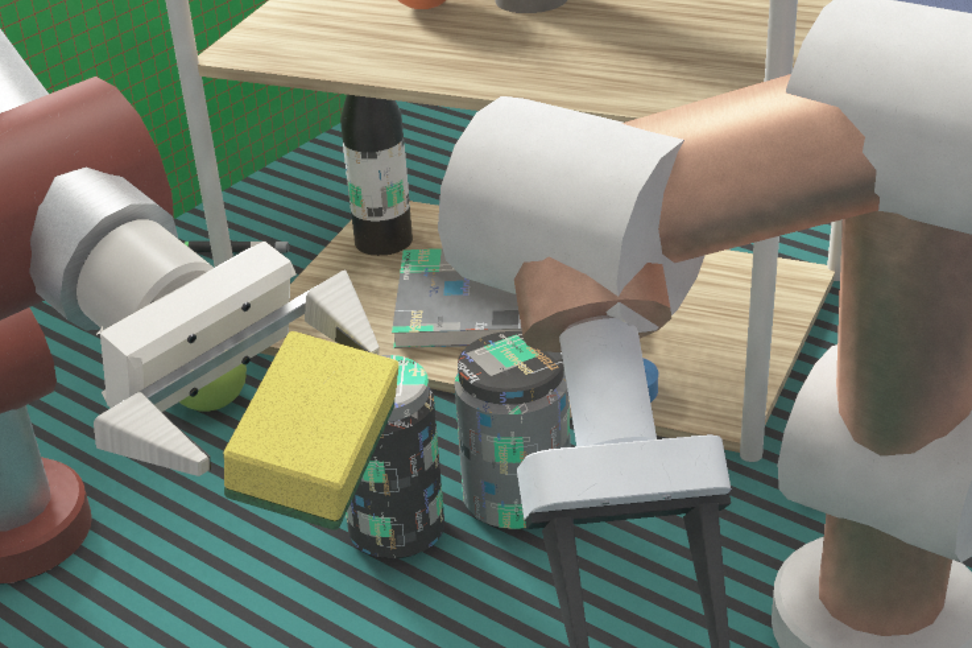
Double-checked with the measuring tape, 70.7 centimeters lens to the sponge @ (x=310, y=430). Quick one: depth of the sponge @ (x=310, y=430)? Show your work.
Depth: about 70.7 cm (your figure)
So the depth is 70.7 cm.
